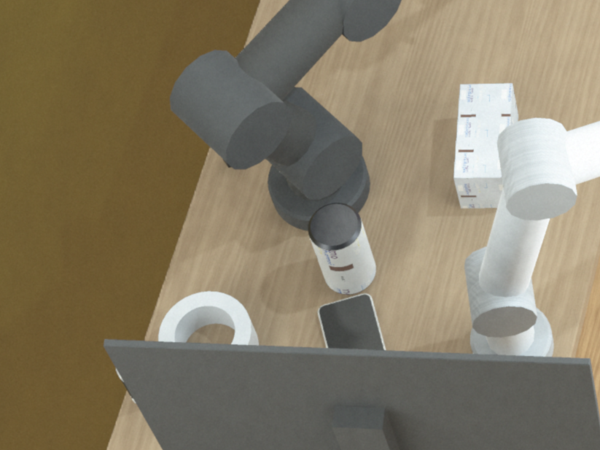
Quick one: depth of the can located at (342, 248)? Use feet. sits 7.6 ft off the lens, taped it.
7.6 ft

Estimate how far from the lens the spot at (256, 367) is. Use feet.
Approx. 6.7 ft

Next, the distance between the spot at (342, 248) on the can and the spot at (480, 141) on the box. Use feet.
Approx. 0.7 ft

